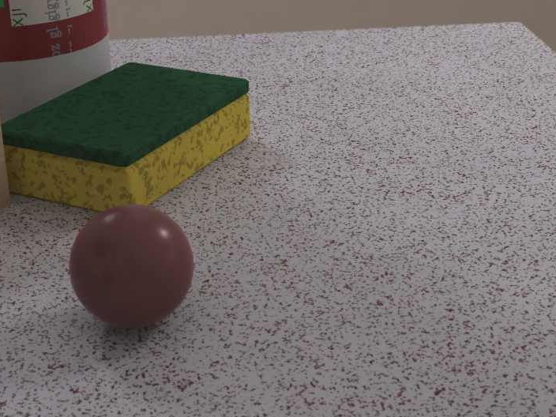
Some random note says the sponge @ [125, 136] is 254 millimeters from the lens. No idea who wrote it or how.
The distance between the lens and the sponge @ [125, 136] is 450 millimeters.
